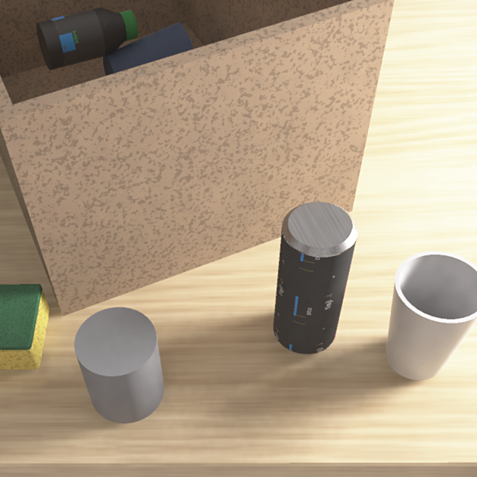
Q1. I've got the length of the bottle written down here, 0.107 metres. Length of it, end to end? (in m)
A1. 0.107 metres

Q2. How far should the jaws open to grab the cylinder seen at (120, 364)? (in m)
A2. 0.058 metres

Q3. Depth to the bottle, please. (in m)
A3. 0.713 metres

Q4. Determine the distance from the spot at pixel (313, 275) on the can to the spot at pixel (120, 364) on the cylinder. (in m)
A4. 0.152 metres

